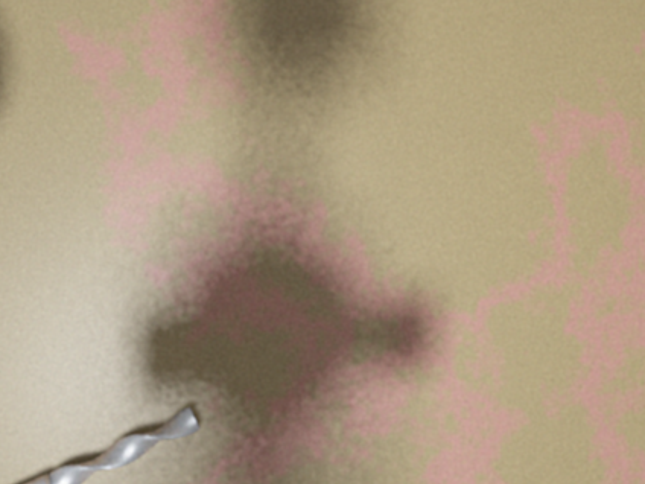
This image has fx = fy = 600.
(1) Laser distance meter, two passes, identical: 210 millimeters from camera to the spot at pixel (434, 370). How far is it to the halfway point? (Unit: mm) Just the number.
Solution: 105
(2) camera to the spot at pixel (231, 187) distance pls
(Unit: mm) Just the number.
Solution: 195
